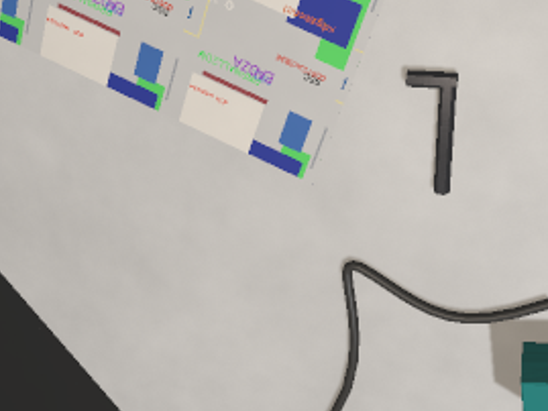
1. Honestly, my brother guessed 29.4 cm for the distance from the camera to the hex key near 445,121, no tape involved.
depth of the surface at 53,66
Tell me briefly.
The depth of the surface at 53,66 is 42.4 cm.
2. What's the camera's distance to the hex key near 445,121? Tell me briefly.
The hex key near 445,121 is at a depth of 34.2 cm.
